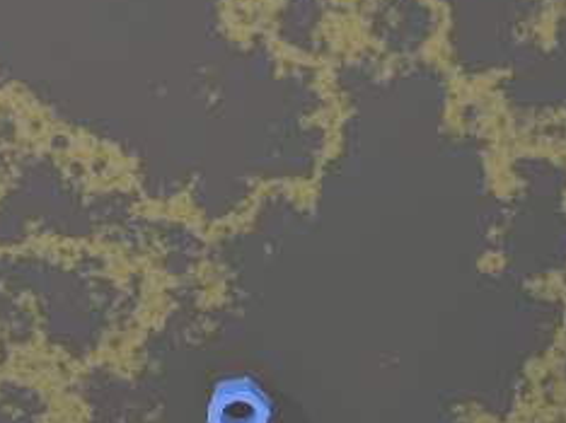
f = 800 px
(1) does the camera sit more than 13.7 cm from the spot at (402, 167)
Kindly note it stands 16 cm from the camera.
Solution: Yep.
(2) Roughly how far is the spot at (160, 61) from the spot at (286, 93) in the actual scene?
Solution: 2.5 cm.
